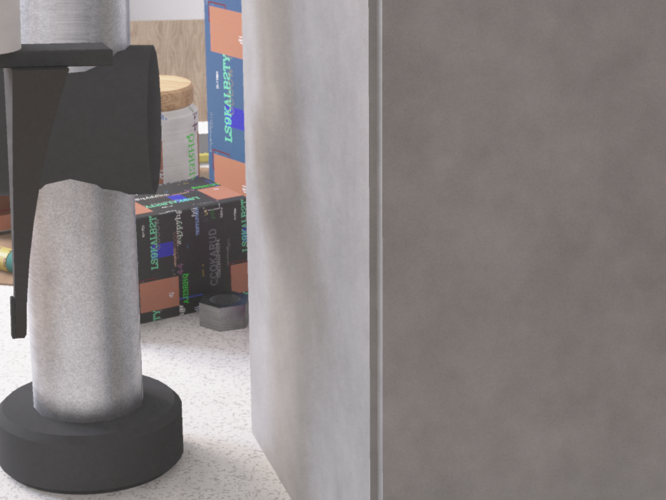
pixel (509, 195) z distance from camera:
85.9cm.
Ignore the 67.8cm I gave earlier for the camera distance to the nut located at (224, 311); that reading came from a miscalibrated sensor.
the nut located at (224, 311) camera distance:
130.5cm.
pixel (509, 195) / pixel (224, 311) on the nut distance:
47.6cm.
